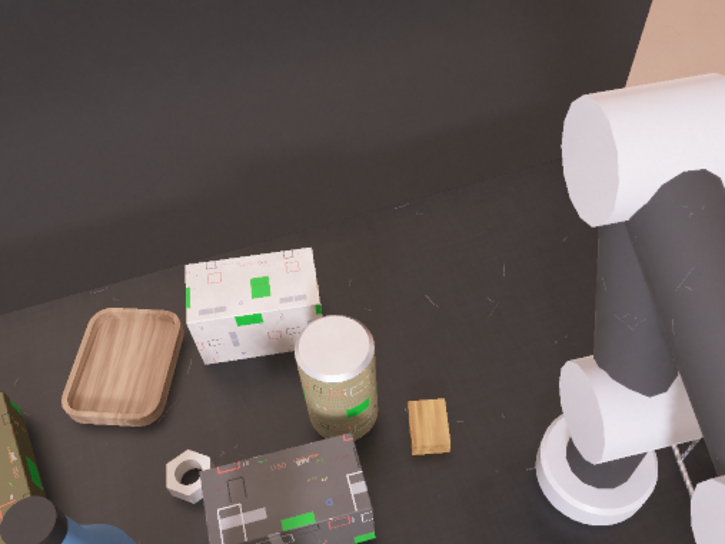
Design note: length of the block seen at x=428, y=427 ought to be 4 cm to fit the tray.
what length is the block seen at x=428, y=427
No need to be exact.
5 cm
